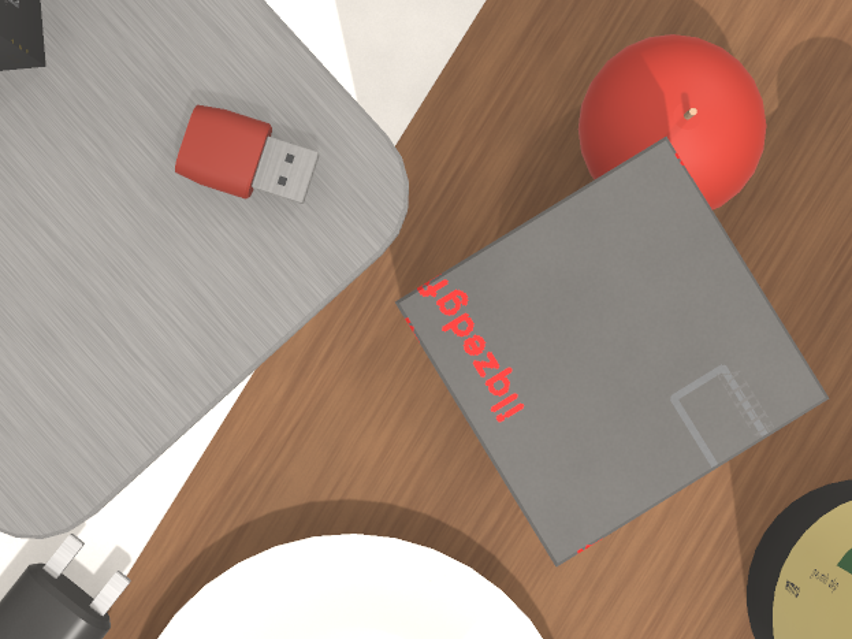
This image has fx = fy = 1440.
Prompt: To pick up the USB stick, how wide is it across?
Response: 0.017 metres

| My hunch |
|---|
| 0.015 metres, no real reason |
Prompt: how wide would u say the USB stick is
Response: 0.017 metres

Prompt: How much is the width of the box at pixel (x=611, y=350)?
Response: 0.075 metres

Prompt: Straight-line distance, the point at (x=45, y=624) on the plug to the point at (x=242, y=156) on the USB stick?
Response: 0.27 metres

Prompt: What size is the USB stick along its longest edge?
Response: 0.03 metres

